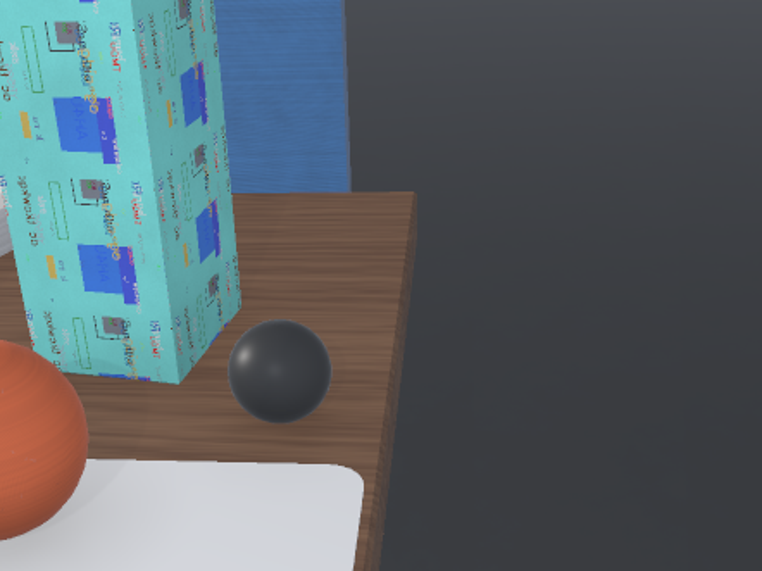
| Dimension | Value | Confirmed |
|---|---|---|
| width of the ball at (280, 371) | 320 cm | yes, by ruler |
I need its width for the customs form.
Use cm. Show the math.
320 cm can't be right, so I'll go by the picture.
Depth: about 41.7 cm
Edges: (228, 371), (330, 371)
Apparent span = 330 - 228 = 102 px
Focal length: about 1120 px
True span = depth * apparent span / focal length = 41.7 * 102 / 1120 = 3.8 cm
